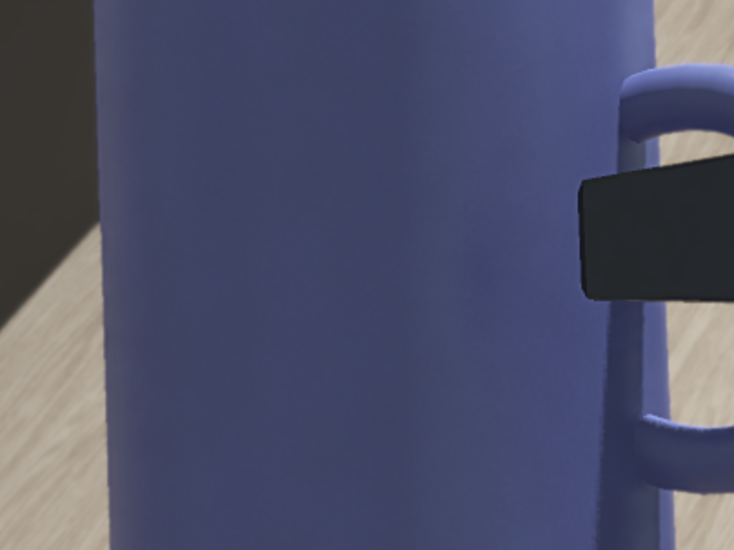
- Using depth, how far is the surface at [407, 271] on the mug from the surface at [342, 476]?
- 3 cm.
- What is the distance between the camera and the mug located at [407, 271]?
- 38.2 cm.
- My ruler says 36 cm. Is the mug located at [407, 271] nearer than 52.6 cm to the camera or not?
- Yep.
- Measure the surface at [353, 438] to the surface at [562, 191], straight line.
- 4.5 cm.
